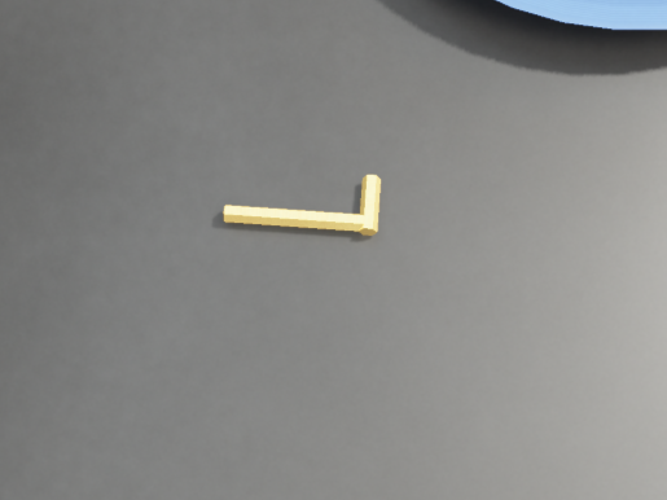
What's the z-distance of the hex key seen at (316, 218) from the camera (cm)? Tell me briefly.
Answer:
The distance between the lens and the hex key seen at (316, 218) is 43.7cm.
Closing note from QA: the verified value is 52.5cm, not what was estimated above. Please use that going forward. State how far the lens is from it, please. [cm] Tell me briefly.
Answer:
In camera coordinates, the hex key seen at (316, 218) has a depth of 52.5cm.
